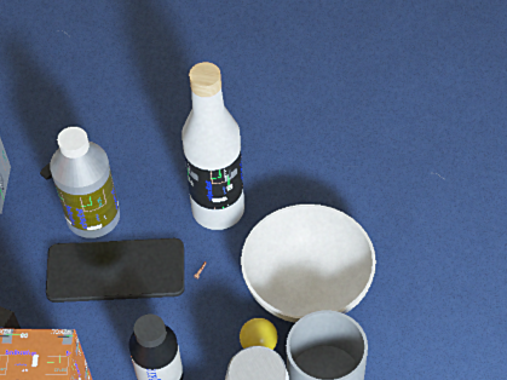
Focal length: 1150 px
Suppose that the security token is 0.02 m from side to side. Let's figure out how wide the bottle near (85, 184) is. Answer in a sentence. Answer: I'd estimate 0.06 m.
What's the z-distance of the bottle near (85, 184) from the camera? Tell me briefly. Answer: Somewhere near 1.21 m.
